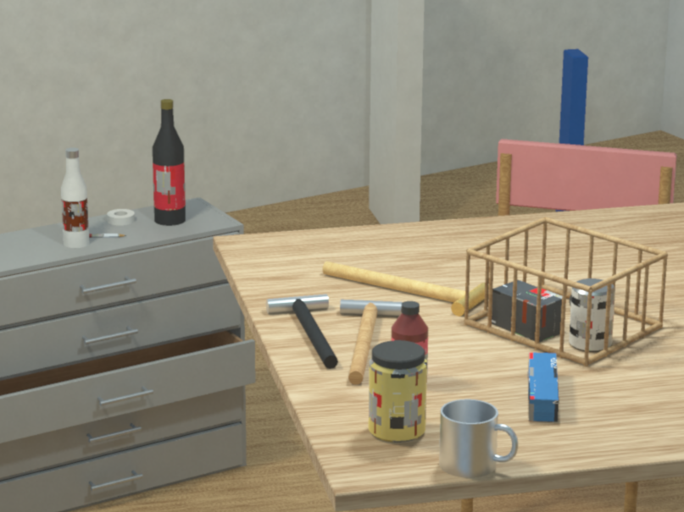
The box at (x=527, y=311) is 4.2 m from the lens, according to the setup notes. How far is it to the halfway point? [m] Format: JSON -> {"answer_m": 2.1}
